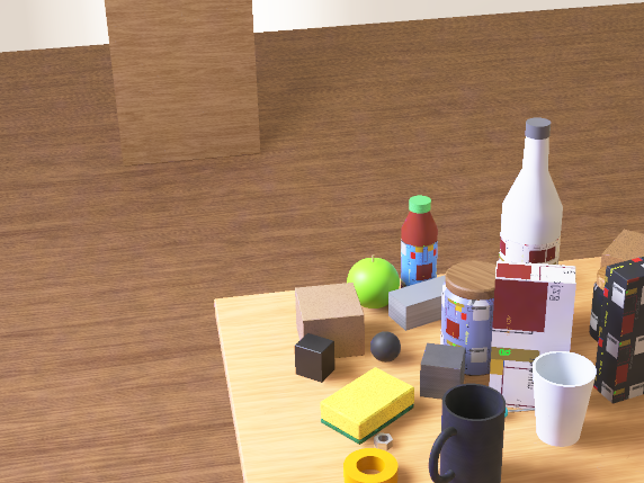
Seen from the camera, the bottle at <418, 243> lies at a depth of 153 cm.
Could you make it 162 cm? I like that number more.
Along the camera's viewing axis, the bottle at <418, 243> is 153 cm out.
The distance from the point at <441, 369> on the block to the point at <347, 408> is 13 cm.
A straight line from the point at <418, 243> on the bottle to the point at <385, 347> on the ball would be 18 cm long.
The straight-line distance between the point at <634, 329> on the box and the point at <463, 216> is 254 cm.
